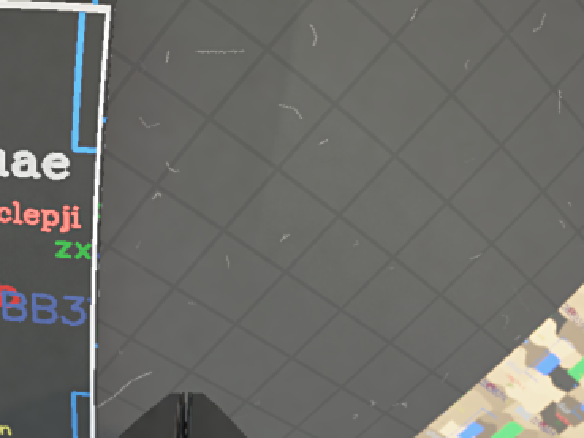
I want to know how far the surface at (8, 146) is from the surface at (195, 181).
Around 7 cm.
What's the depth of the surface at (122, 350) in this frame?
Roughly 26 cm from the viewpoint.
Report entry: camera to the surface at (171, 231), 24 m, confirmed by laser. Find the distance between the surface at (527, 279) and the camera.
Looks like 28 cm.
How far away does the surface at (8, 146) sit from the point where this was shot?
It's roughly 18 cm from the lens.
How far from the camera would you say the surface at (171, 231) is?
That 24 m doesn't fit this picture. I'd estimate 24 cm.
